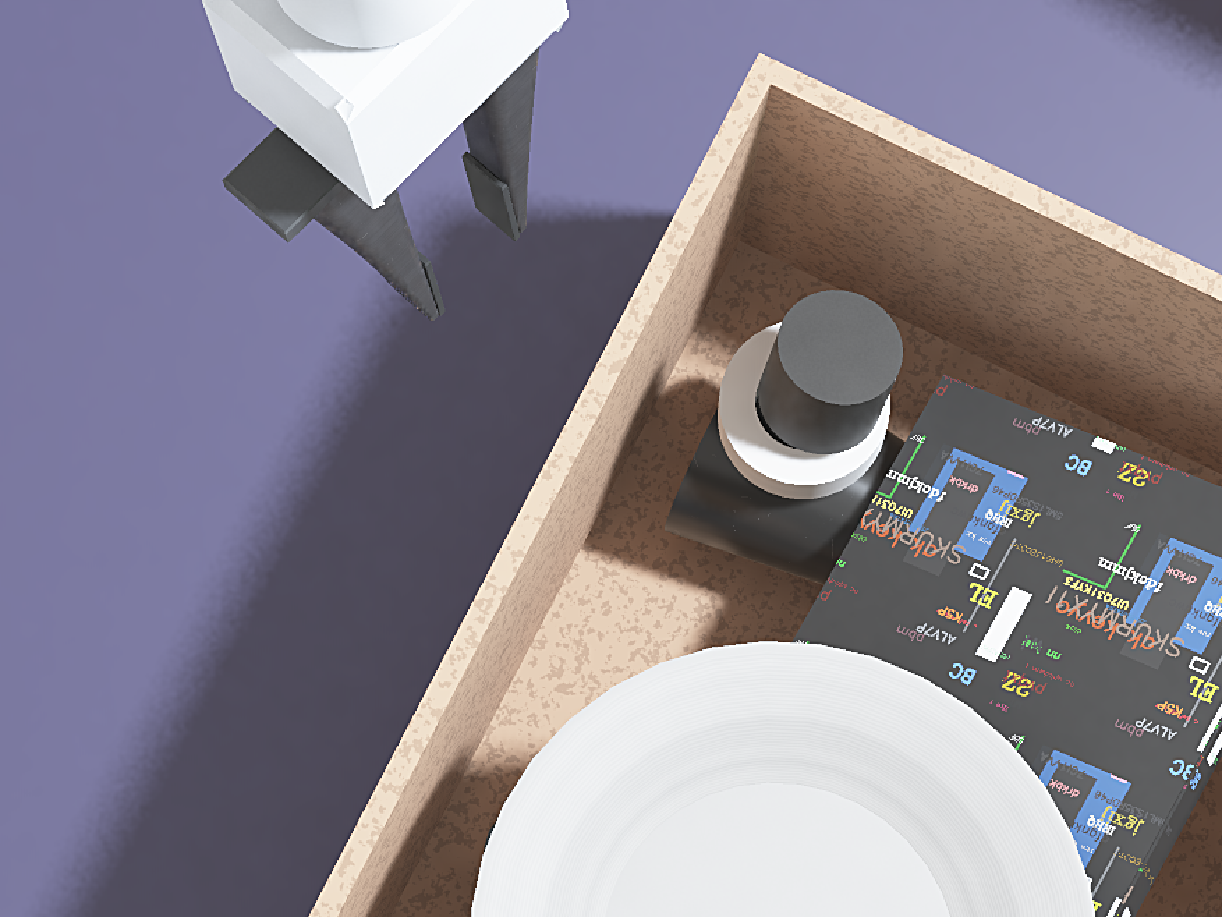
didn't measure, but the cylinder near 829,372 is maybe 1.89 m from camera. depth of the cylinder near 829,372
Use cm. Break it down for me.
Real size ≈ 3.9 cm
Edges: (771, 350), (888, 394)
Size in pixels = √((888 − 771)² + (394 − 350)²) = 125 px
Focal length ≈ 5020 px
Distance from the camera = focal length × real size / size in pixels = 5020 × 3.9 / 125 = 156.6 cm
